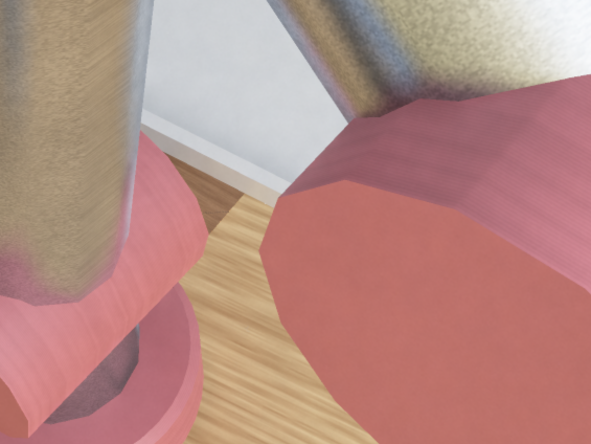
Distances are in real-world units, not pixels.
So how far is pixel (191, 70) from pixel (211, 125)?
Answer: About 3.7 cm
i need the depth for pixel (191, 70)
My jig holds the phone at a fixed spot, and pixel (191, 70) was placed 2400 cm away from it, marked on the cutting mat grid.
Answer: 2400 cm can't be right. It looks like about 71.9 cm.
